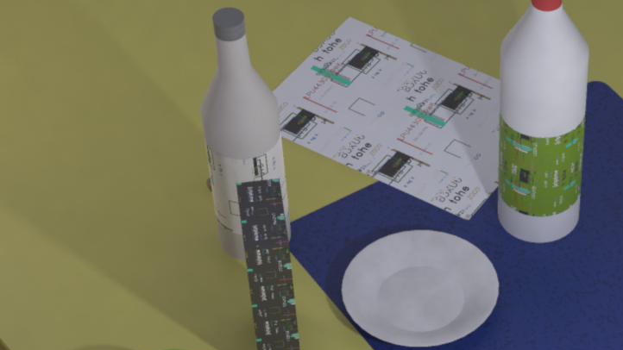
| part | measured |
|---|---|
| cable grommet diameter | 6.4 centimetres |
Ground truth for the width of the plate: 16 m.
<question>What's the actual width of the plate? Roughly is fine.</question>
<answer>About 16 centimetres, going by the photo. Is 16 m a typo?</answer>
